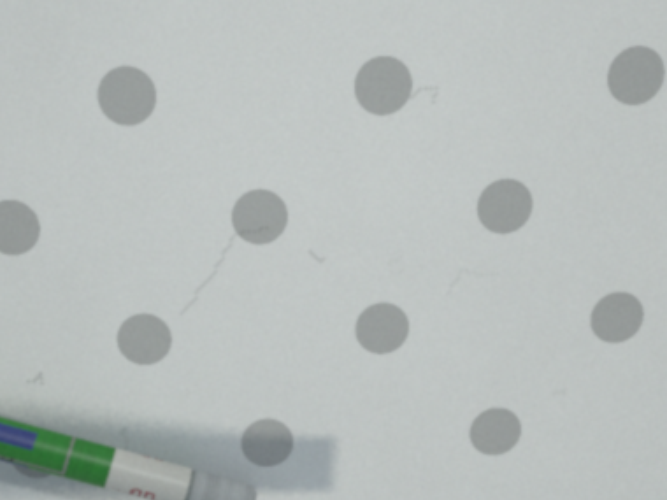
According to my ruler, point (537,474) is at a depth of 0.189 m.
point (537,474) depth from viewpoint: 0.189 m
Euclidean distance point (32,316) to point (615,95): 0.116 m
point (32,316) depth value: 0.168 m
